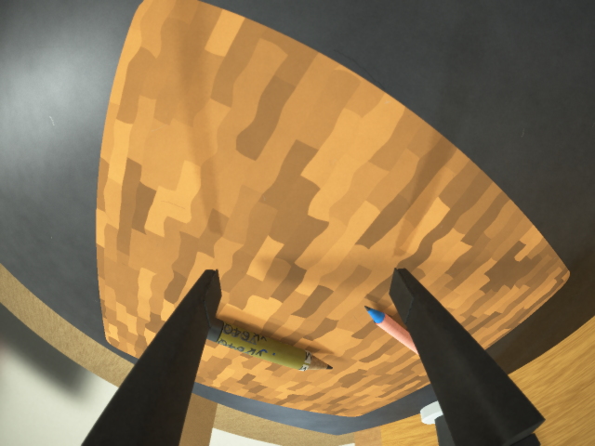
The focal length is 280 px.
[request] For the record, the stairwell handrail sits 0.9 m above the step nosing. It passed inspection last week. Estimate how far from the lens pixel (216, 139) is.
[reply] Approximately 0.11 m
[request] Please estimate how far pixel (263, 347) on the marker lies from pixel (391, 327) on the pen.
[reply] Approximately 0.09 m
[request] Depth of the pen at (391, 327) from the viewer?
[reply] Approximately 0.17 m
